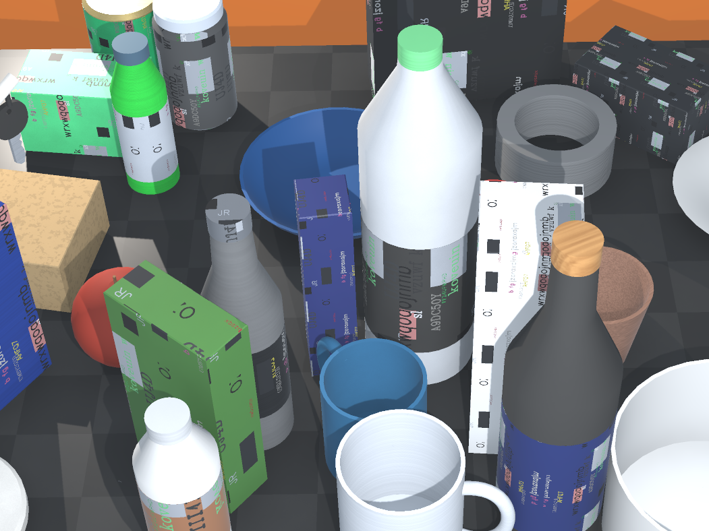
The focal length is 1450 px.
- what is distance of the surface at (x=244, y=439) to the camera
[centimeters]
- 104.1 cm.
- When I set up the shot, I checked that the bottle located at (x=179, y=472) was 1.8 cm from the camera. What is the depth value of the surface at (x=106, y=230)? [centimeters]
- 128.4 cm.
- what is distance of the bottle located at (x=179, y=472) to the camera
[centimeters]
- That 1.8 cm doesn't fit this picture. I'd estimate 96.6 cm.
